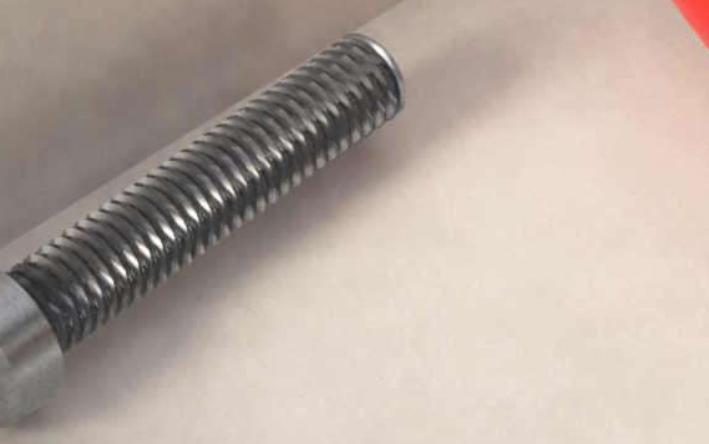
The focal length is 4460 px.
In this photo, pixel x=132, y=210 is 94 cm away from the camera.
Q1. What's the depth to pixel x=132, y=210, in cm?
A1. 94 cm.

